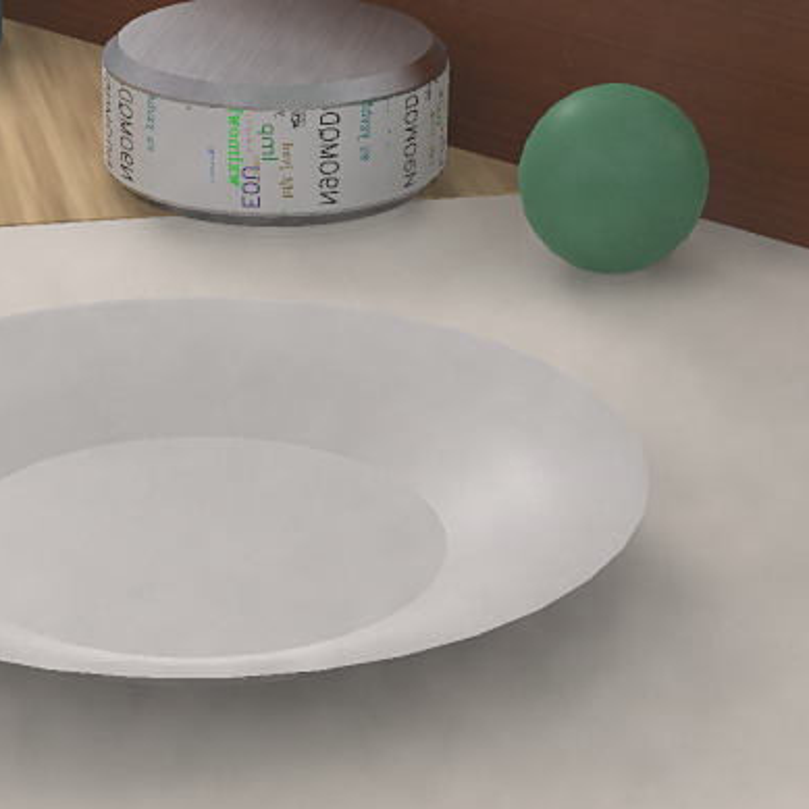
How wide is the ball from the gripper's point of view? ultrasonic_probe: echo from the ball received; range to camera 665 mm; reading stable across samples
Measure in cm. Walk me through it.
Distance from the camera ≈ 66.5 cm (as stated)
Edges: (524, 149), (701, 208)
Apparent span = sqrt((701 - 524)^2 + (208 - 149)^2) = 187 px
Focal length ≈ 2970 px
Physical span = distance from the camera * apparent span / focal length = 66.5 * 187 / 2970 = 4.2 cm
